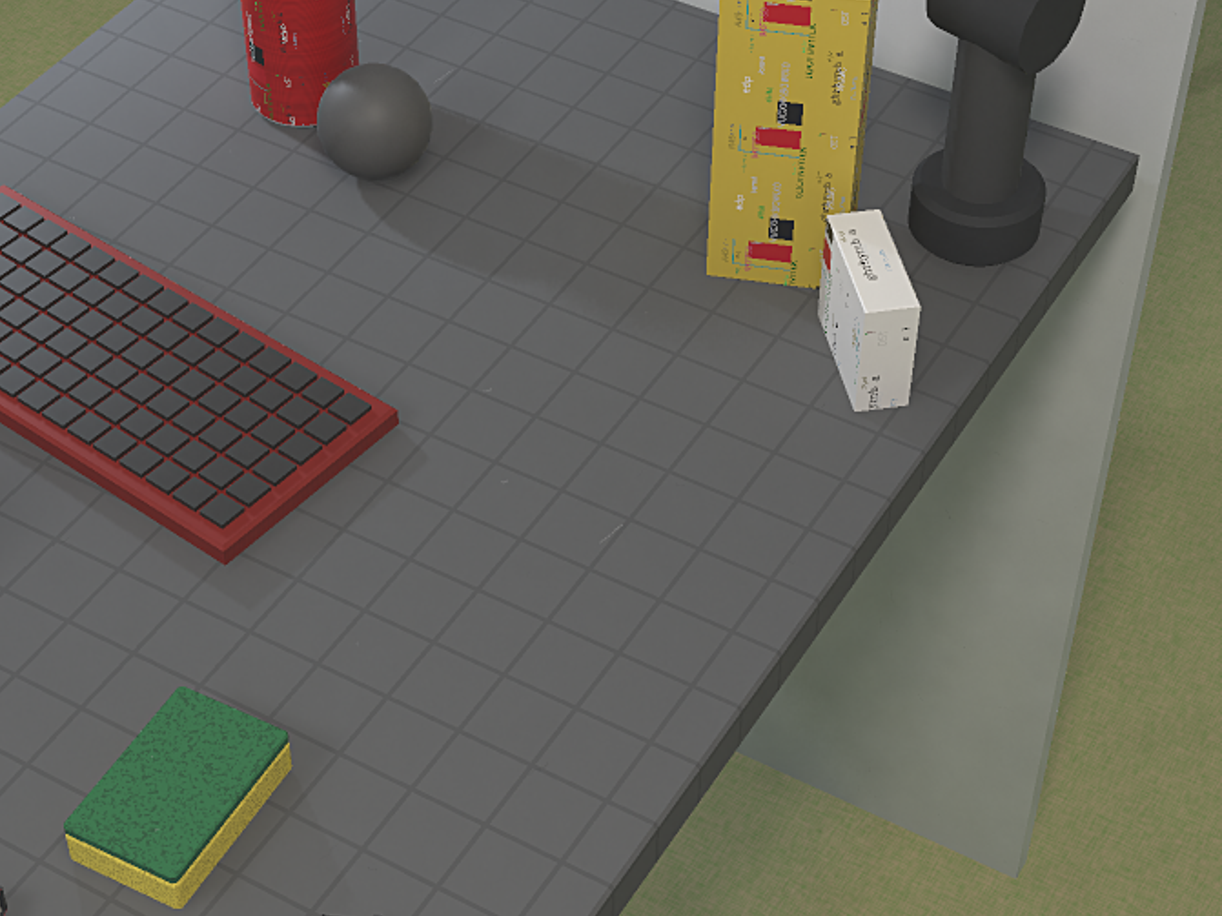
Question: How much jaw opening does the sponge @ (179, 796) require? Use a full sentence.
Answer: Measured across, the sponge @ (179, 796) comes to 6.5 centimeters.

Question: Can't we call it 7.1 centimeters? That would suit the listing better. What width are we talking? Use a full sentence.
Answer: Width-wise, the sponge @ (179, 796) comes in at 6.5 centimeters.

